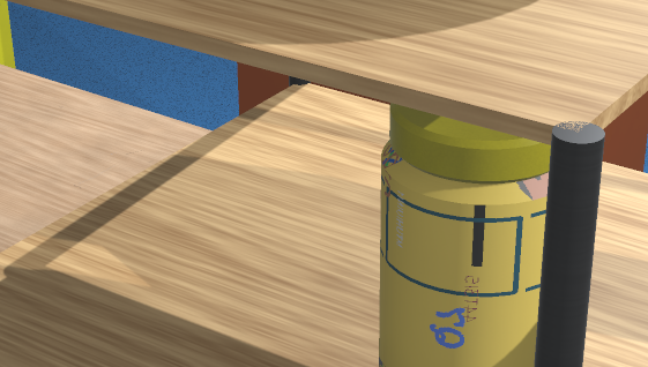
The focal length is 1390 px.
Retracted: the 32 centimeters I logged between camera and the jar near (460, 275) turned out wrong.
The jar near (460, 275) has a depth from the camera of 44 centimeters.
